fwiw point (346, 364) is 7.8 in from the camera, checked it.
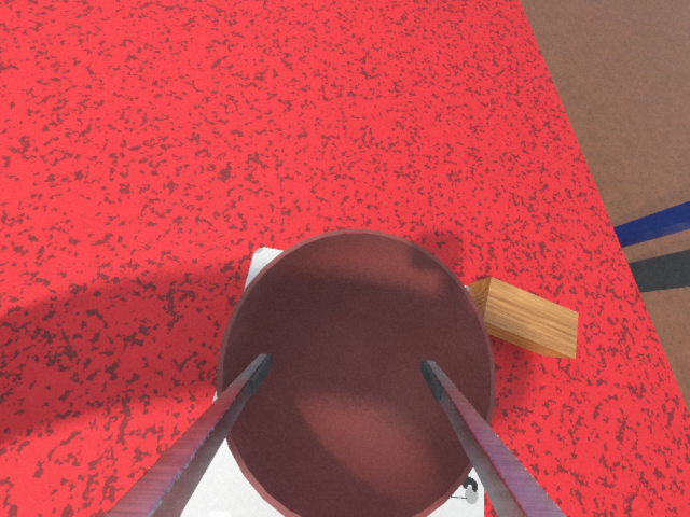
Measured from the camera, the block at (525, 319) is 8.1 in away.
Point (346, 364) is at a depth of 7.8 in.
